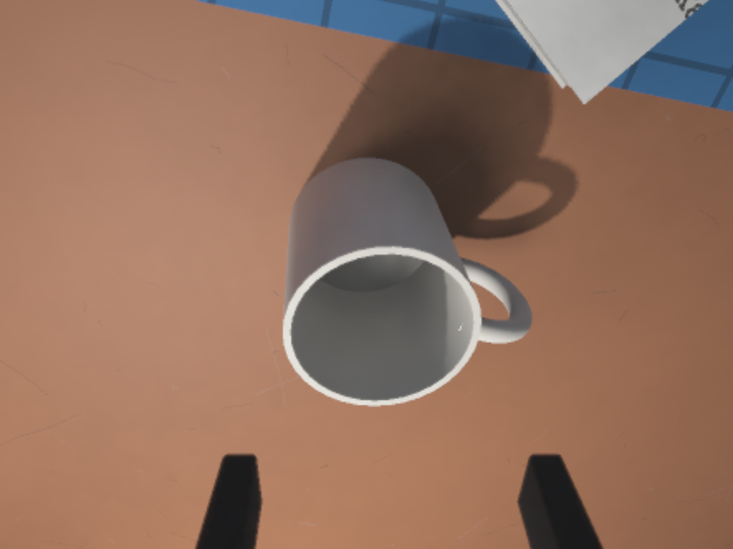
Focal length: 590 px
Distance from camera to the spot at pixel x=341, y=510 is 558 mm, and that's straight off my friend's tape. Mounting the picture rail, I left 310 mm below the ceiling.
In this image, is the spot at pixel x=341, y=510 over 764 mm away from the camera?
nope
